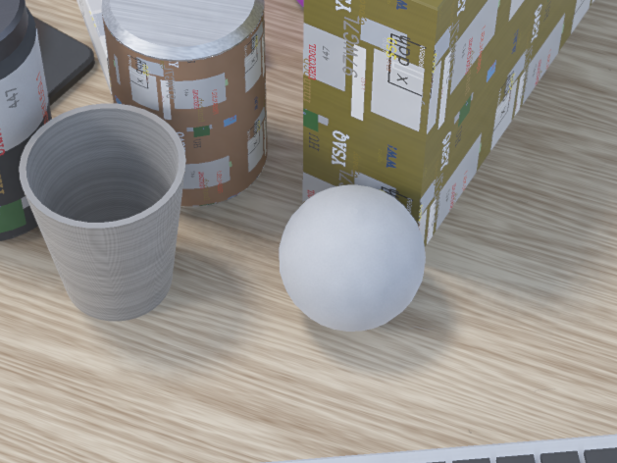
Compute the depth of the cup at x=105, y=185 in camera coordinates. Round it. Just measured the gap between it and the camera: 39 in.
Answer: 39 in
